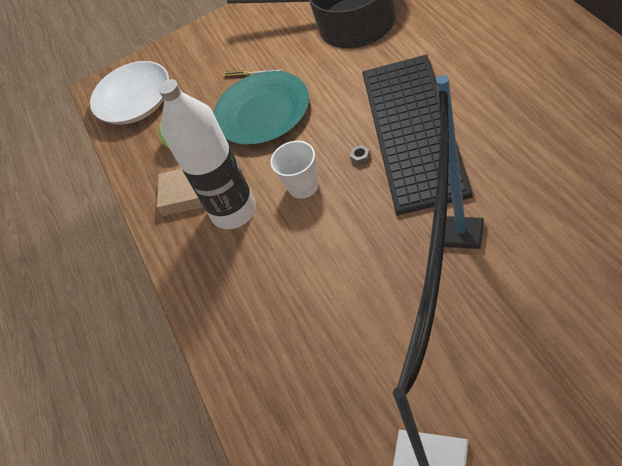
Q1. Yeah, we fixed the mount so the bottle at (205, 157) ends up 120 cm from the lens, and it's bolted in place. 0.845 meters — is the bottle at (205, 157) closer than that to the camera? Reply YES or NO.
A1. NO

